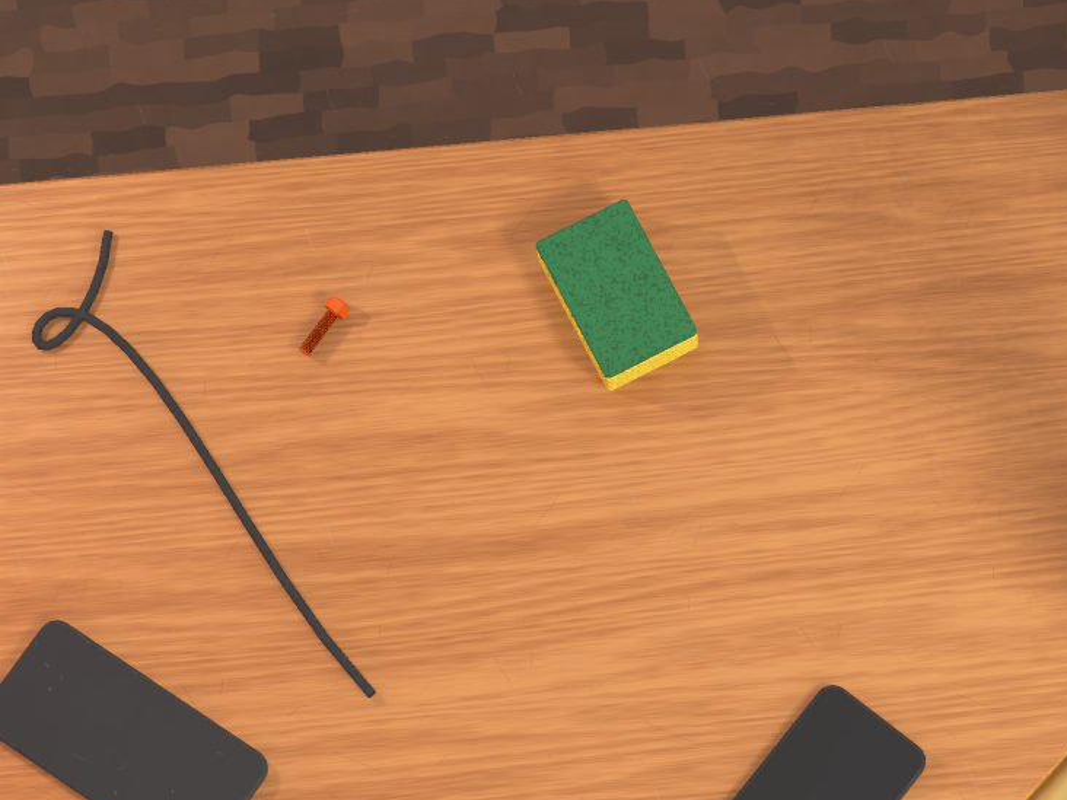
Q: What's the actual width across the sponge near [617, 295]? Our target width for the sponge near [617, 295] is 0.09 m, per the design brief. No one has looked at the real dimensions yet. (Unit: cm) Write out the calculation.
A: Depth ≈ 244.5 cm
Edges: (570, 319), (664, 269)
Size in pixels = √((664 − 570)² + (319 − 269)²) = 106 px
Focal length ≈ 4210 px
Physical size = depth × size in pixels ÷ focal length = 244.5 × 106 ÷ 4210 = 6.2 cm
